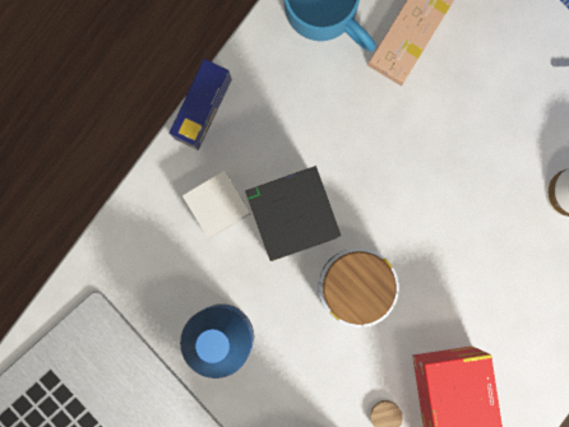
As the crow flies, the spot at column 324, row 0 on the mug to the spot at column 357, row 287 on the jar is 0.31 m.
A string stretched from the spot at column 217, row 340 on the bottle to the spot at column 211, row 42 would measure 1.02 m.
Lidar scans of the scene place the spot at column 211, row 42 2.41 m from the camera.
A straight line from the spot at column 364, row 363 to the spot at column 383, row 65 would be 0.3 m long.
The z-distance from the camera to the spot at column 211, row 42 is 2.41 m.
